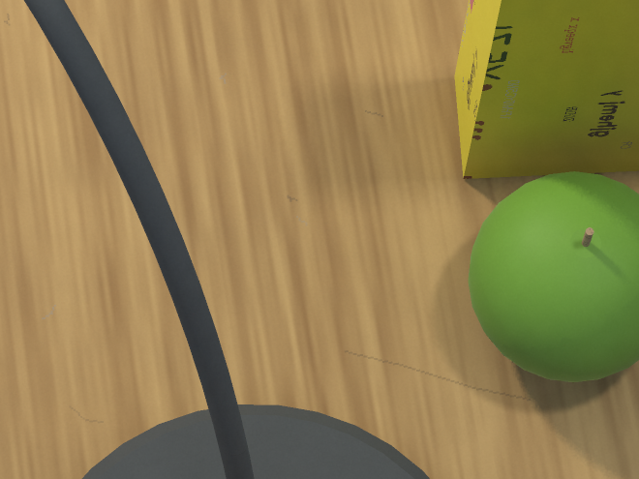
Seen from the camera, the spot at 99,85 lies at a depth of 58 cm.
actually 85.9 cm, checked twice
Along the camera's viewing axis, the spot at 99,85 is 85.9 cm out.
